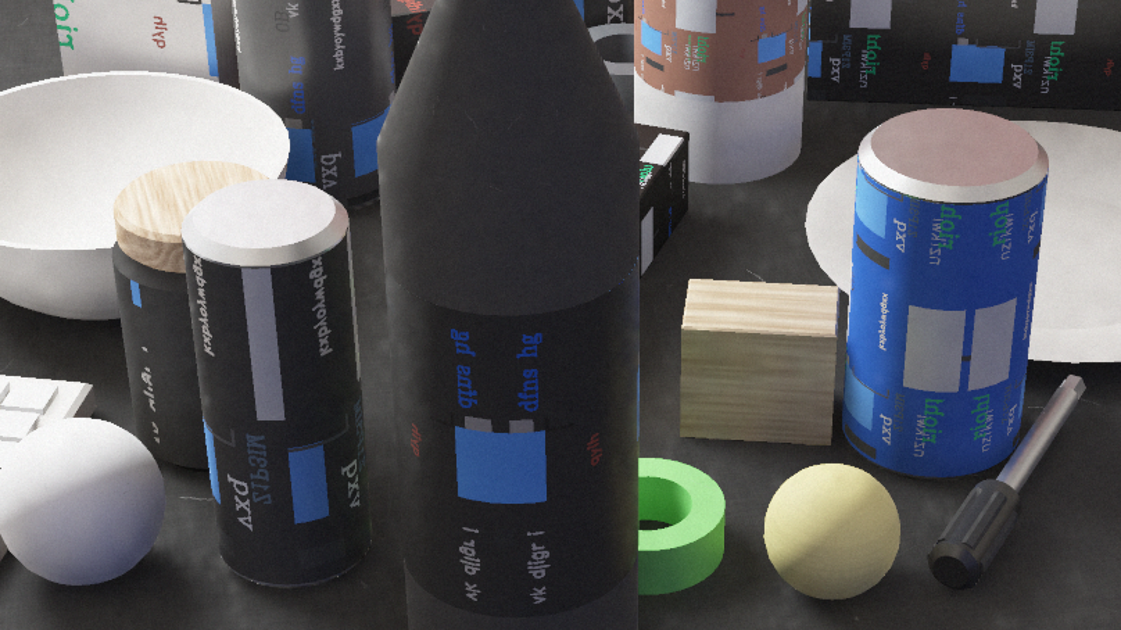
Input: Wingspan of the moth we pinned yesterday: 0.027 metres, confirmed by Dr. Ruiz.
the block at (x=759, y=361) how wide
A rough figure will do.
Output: 0.06 metres.
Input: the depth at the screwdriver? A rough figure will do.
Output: 0.84 metres.
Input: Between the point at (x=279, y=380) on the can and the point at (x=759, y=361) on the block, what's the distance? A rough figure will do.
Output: 0.19 metres.
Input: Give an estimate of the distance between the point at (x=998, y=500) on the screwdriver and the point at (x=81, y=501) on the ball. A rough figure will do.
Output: 0.31 metres.
